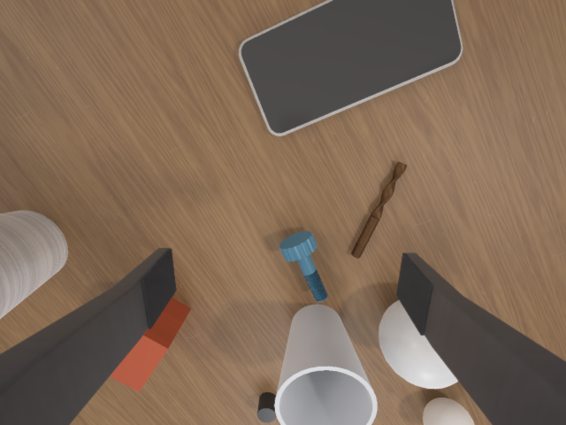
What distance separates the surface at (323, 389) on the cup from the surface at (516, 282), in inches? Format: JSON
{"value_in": 7.4}
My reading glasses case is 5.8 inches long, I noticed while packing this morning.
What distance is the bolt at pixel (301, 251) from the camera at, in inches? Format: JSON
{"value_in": 8.6}
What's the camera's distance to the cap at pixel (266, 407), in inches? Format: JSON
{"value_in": 10.9}
